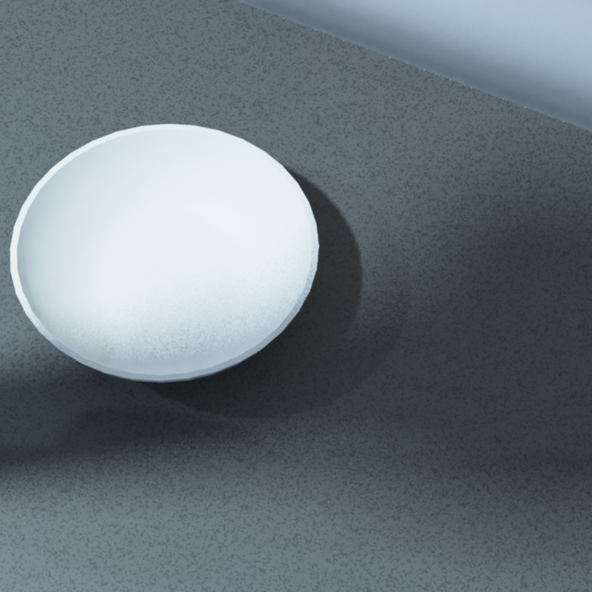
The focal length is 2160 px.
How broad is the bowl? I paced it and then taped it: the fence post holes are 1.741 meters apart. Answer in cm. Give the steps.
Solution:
Depth ~ 101.5 cm
Edges: (10, 253), (317, 253)
Size in the image = 317 - 10 = 307 px
True size = depth * size in the image / focal length = 101.5 * 307 / 2160 = 14.4 cm
